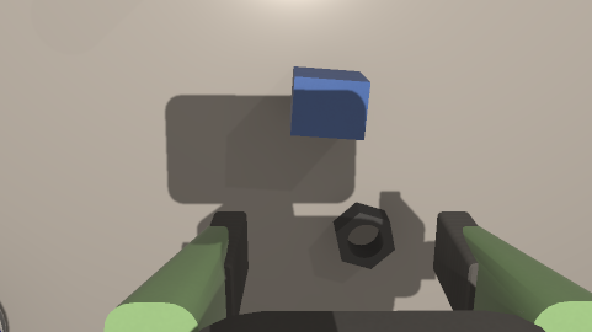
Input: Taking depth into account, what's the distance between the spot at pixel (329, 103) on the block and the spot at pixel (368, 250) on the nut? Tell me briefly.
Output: Somewhere around 8.4 cm.
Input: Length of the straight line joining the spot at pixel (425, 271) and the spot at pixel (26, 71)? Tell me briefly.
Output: I'd say 20.7 cm.
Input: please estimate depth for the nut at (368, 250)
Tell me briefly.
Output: I'd estimate 25.2 cm.
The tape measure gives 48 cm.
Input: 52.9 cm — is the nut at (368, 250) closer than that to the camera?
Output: yes
